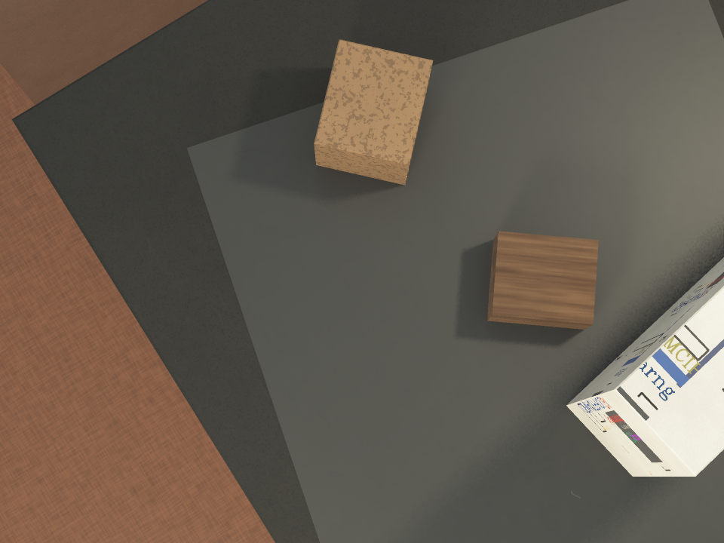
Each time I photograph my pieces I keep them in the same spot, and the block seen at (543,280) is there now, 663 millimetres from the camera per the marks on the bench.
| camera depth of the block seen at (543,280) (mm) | 663 |
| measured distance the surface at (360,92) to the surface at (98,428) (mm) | 807 |
